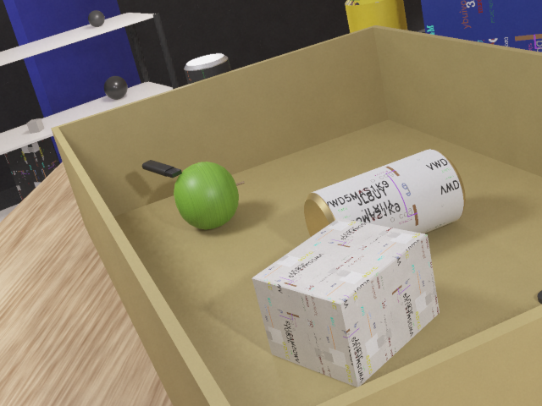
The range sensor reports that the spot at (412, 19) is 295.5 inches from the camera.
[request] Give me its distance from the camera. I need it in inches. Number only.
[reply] 295.5
